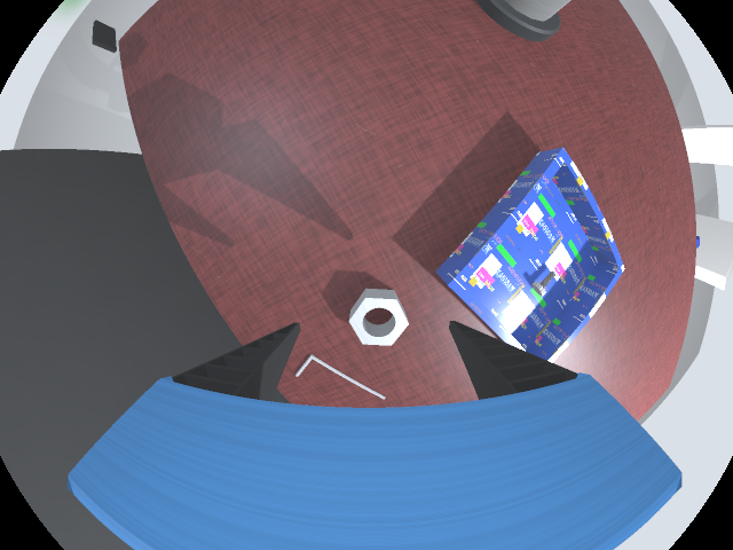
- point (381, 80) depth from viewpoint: 15 cm
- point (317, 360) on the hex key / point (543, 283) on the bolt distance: 21 cm
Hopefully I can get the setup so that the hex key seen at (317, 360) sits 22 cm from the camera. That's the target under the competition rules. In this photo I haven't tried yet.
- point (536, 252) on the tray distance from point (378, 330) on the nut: 15 cm
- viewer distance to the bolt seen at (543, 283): 18 cm
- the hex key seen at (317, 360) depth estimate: 21 cm
